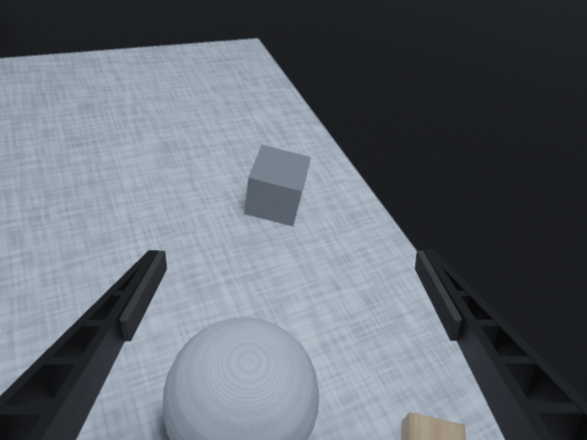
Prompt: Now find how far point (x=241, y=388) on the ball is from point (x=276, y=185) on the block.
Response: ~14.7 cm

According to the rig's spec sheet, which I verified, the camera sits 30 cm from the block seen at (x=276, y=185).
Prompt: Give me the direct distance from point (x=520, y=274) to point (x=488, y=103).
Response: 91.5 cm

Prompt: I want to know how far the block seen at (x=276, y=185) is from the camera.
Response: That's 30 cm.

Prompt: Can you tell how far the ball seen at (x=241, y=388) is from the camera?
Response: 17.9 cm from the camera.

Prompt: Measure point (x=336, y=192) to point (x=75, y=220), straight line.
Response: 17.8 cm

